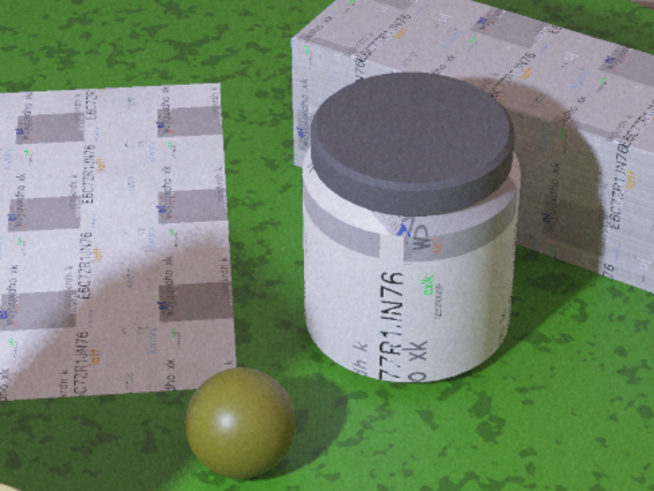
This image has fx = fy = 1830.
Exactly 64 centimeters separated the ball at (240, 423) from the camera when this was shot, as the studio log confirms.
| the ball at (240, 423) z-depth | 64 centimeters |
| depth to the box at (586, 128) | 71.9 centimeters |
